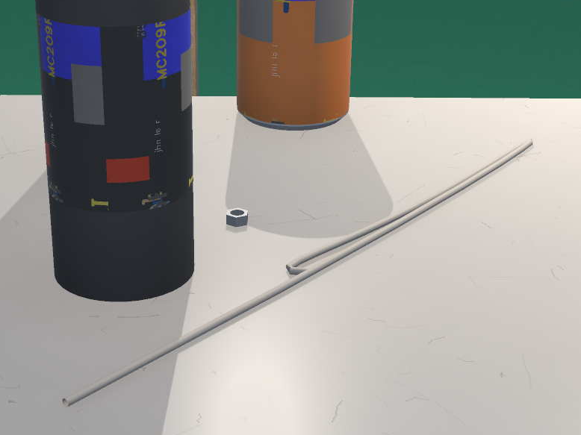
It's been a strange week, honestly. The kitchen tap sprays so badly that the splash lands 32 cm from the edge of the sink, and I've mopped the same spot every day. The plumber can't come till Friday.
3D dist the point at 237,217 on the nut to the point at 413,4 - 373.9 cm
